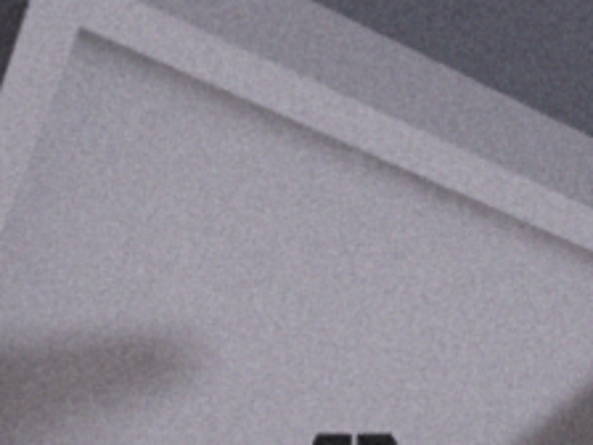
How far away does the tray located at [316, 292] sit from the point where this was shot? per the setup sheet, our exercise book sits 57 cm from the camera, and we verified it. 14.3 cm
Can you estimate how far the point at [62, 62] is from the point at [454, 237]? 6.4 cm
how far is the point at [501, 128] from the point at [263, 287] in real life 4.7 cm
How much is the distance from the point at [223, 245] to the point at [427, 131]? 4.3 cm
